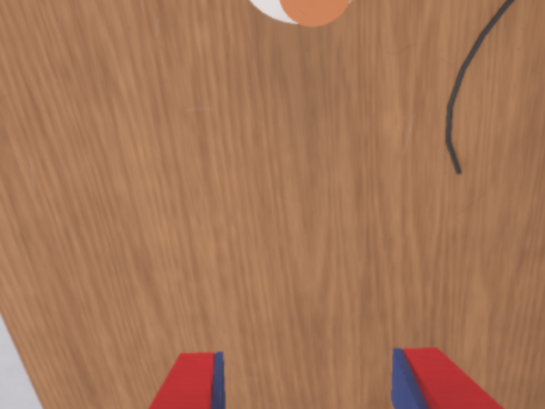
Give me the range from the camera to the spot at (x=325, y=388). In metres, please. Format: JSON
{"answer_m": 0.704}
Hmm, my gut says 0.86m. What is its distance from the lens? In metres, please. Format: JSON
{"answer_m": 0.704}
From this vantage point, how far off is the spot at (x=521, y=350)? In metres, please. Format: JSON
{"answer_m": 0.677}
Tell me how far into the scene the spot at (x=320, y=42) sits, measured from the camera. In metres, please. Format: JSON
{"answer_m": 0.483}
